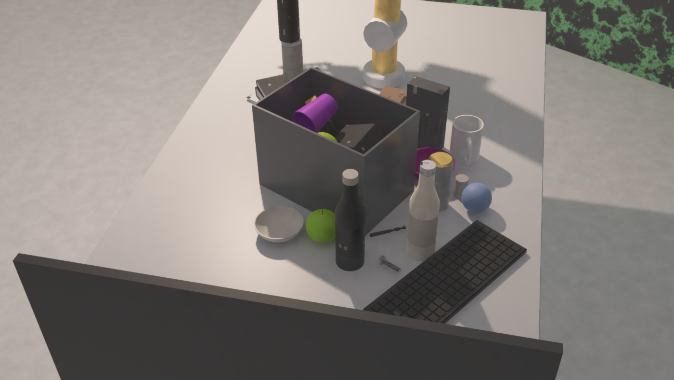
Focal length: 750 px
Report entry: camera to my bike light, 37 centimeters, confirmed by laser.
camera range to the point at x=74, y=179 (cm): 315
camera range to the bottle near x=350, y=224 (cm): 144
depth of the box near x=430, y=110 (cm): 176
